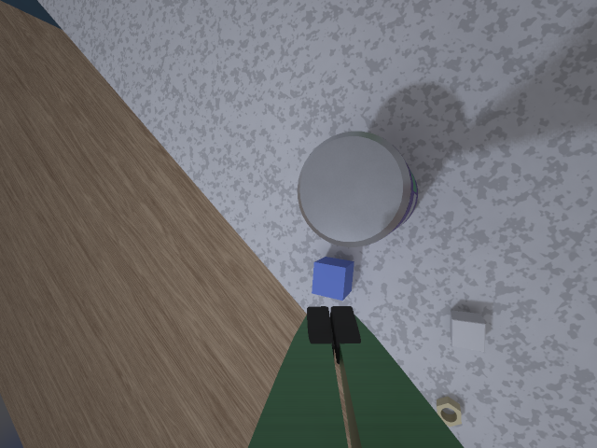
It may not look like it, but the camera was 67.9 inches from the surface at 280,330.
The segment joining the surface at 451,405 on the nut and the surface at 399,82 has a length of 14 inches.
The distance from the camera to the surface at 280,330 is 67.9 inches.
